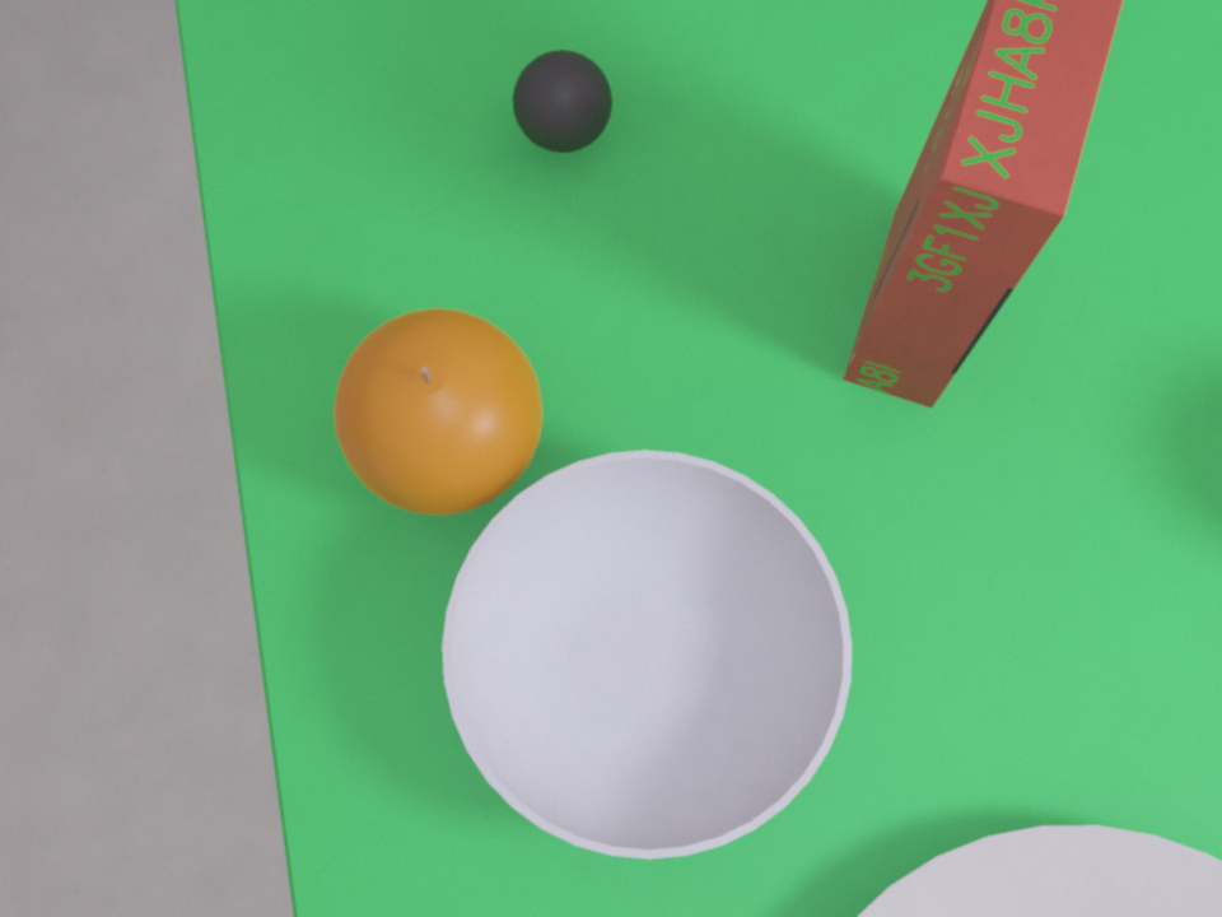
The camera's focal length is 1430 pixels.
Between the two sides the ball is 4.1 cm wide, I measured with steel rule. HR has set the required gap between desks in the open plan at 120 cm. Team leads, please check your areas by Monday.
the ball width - 4.1 cm
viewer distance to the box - 42.8 cm
